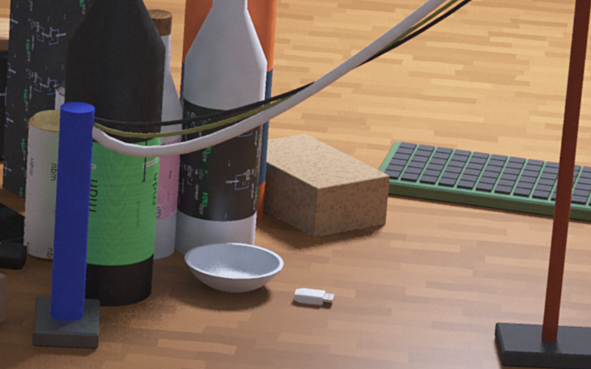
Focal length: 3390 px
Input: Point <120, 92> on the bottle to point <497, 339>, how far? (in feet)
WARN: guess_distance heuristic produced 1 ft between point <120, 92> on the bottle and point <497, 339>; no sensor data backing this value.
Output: roughly 1.3 ft
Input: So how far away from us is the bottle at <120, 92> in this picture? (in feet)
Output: Roughly 9.8 ft from the viewpoint.
